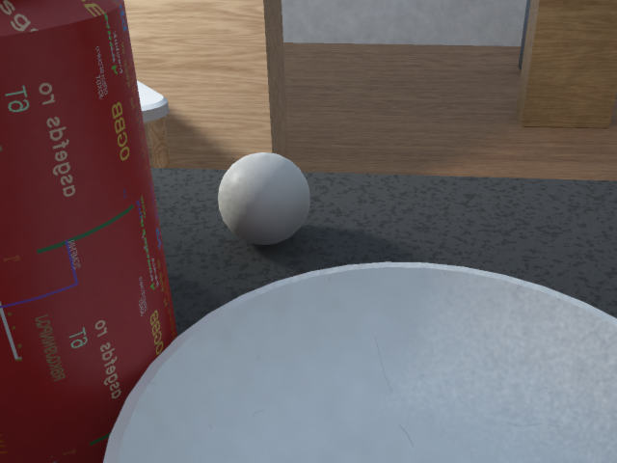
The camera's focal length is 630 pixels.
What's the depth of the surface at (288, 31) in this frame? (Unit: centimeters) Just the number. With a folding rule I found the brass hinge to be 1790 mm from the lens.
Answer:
342.9
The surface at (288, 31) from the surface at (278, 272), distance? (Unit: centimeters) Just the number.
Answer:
337.4
